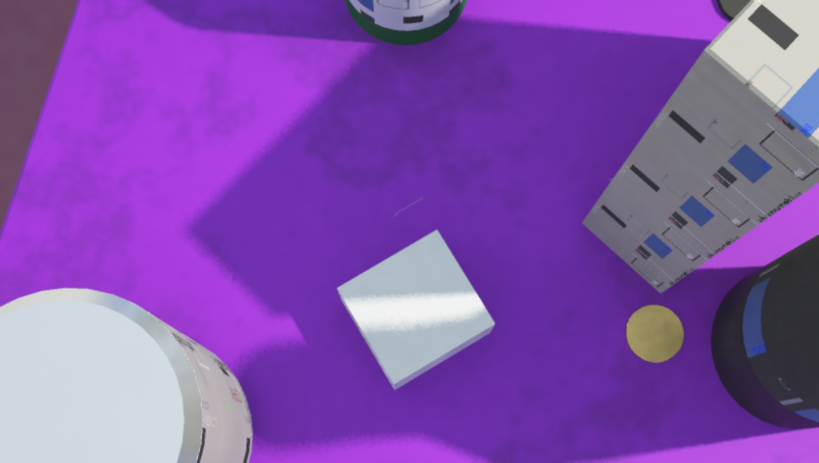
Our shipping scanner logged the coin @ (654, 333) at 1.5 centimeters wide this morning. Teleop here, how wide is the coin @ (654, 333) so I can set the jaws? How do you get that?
Actual span = 1.5 cm (as stated)
There's nothing to calculate: the width is 1.5 cm.
